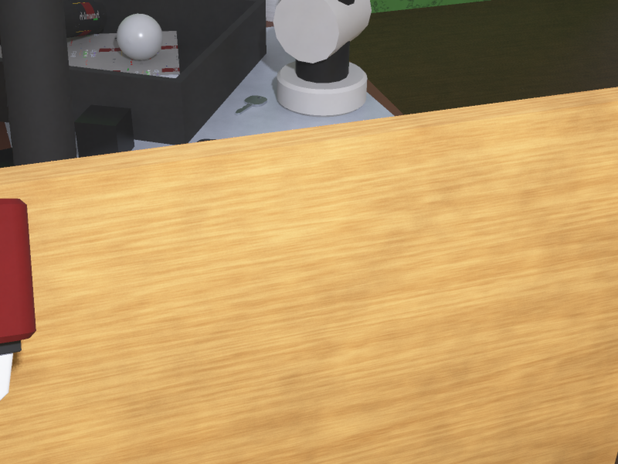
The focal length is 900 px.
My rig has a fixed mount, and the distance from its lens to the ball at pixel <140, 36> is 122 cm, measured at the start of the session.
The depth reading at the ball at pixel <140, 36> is 122 cm.
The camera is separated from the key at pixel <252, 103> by 121 cm.
